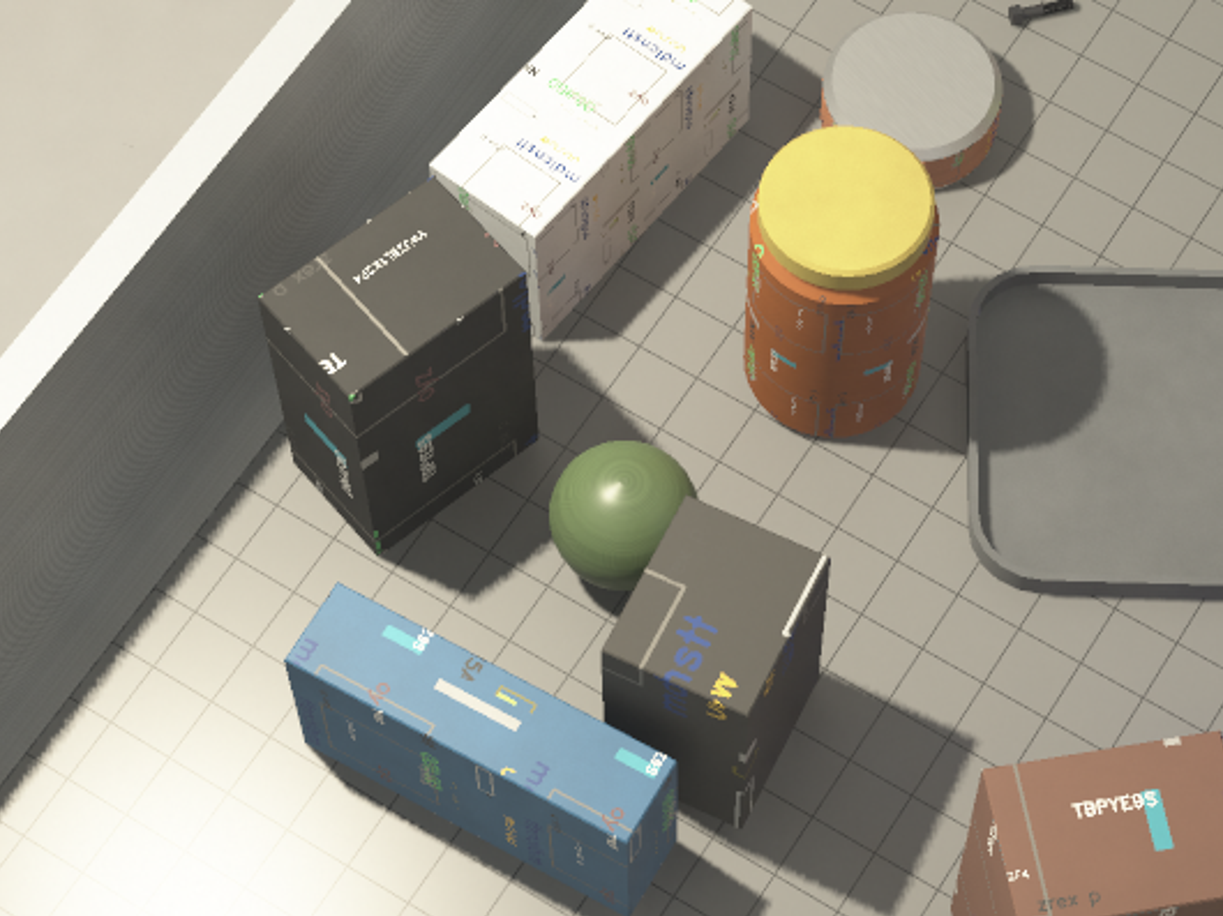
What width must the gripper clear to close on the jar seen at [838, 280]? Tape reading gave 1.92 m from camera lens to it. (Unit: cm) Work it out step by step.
Depth ≈ 192.0 cm, as given
Endpoints: (747, 274), (931, 289)
Size in the image = √((931 − 747)² + (289 − 274)²) = 185 px
Focal length ≈ 3290 px
Actual size = depth × size in the image ÷ focal length = 192.0 × 185 ÷ 3290 = 10.8 cm
